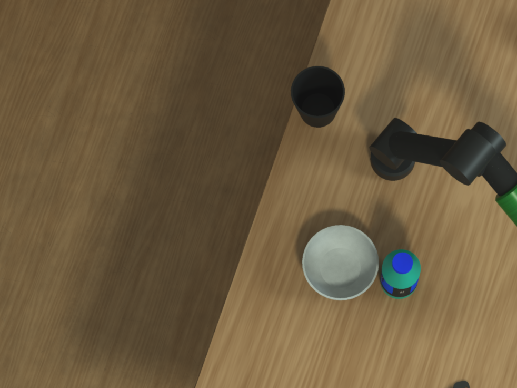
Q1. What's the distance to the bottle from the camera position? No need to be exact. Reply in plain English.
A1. The camera depth at the bottle is 2.6 m.

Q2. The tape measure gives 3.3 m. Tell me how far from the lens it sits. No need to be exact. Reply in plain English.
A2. The bottle has a depth from the camera of 3.3 m.

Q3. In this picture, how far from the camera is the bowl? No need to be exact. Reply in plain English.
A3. The bowl sits 3.5 m from the camera.

